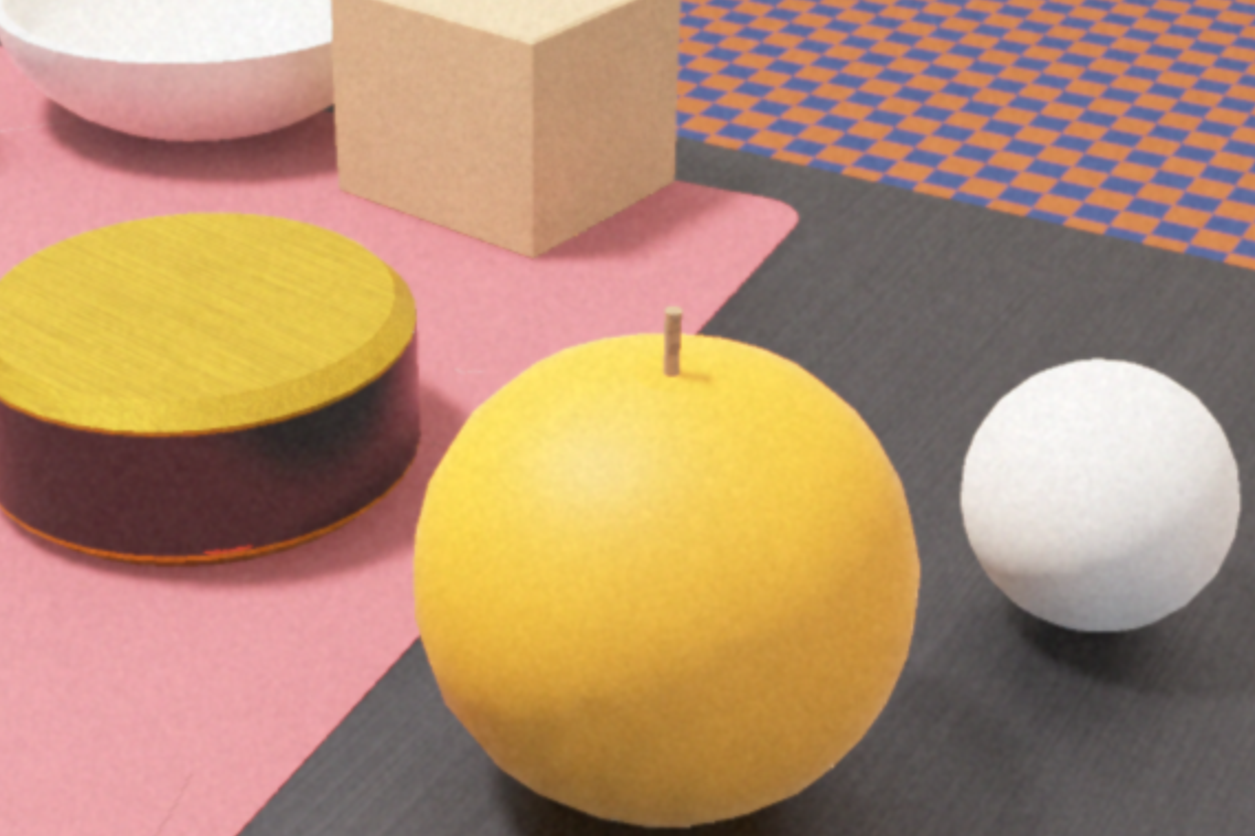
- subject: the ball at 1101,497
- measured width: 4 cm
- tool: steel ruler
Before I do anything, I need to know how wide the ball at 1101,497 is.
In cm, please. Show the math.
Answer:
Physical span ≈ 4.0 cm (your figure)
So the width is 4.0 cm.
